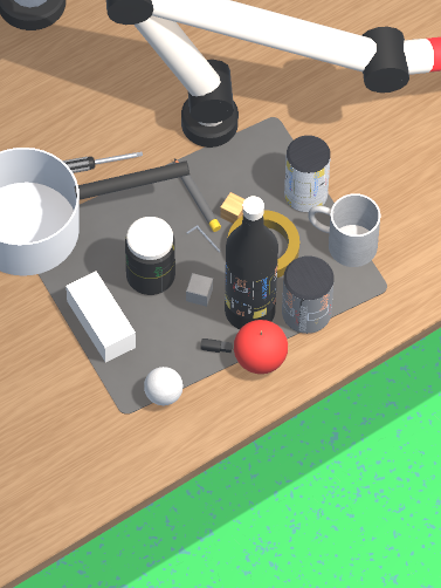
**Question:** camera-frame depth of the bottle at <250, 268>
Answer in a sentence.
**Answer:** In camera coordinates, the bottle at <250, 268> has a depth of 484 cm.

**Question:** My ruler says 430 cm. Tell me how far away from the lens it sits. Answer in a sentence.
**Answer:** The z-distance from the camera to the bottle at <250, 268> is 430 cm.

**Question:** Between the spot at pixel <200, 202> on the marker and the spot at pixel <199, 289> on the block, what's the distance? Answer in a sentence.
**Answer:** Measured point to point, the spot at pixel <200, 202> on the marker and the spot at pixel <199, 289> on the block are 15 cm apart.

